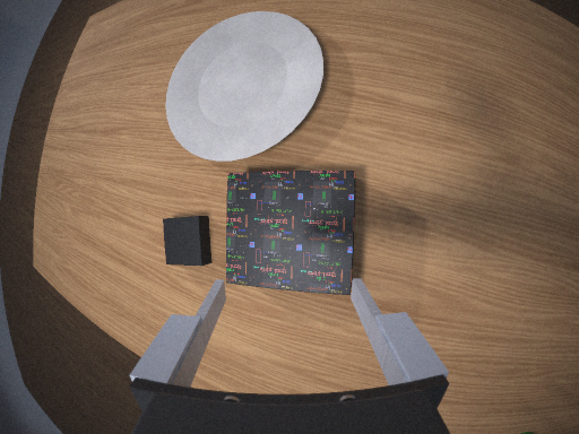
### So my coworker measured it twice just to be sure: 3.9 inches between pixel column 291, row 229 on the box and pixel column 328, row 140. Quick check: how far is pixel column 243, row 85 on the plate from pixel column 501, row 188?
11.9 inches.

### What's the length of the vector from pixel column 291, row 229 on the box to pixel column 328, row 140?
3.9 inches.

